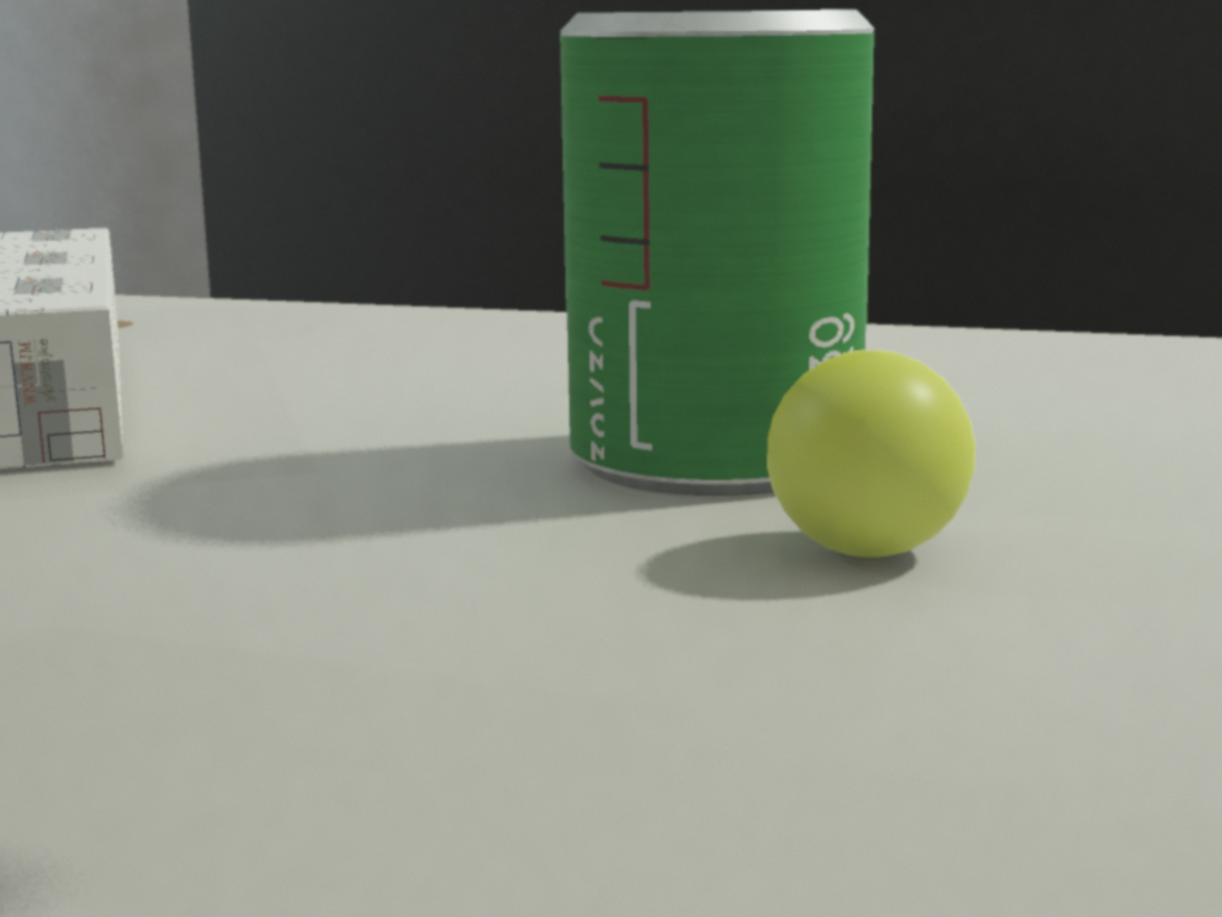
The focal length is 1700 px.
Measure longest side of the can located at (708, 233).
The span of the can located at (708, 233) along its longest direction is 10.9 cm.
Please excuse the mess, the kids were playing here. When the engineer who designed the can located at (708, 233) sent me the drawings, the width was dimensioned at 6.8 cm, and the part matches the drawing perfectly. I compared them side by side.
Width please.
The width of the can located at (708, 233) is 6.8 cm.
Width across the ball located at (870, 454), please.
The width across the ball located at (870, 454) works out to 3.9 cm.
